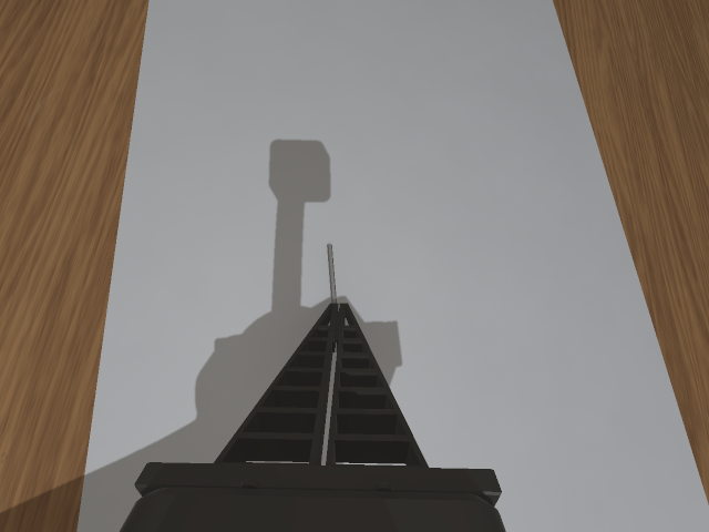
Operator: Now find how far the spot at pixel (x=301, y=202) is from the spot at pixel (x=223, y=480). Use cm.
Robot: 13.6 cm
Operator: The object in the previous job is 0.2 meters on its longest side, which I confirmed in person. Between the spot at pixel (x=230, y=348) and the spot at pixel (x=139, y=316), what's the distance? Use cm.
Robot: 4.7 cm
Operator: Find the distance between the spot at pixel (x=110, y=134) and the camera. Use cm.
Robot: 15.9 cm
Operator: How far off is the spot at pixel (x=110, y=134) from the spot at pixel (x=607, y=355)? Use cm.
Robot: 33.3 cm
